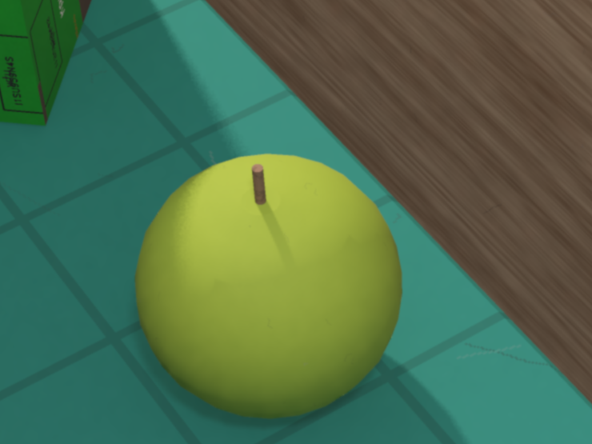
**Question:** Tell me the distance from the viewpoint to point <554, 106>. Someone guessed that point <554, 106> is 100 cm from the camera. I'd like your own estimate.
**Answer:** 95.6 cm

